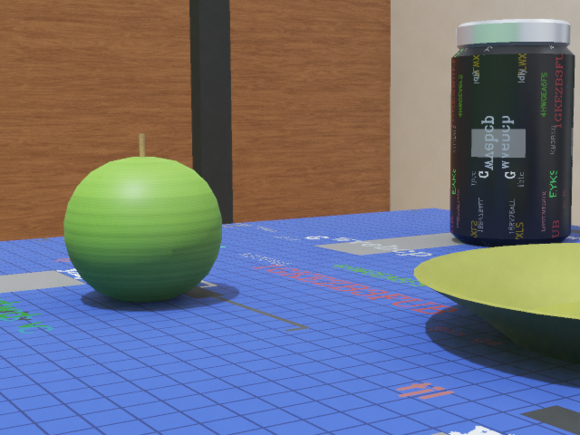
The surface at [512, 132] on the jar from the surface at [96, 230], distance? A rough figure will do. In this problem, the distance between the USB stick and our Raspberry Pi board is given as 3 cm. 27 cm
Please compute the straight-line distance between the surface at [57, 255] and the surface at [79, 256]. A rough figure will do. 17 cm
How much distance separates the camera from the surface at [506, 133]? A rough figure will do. 57 cm
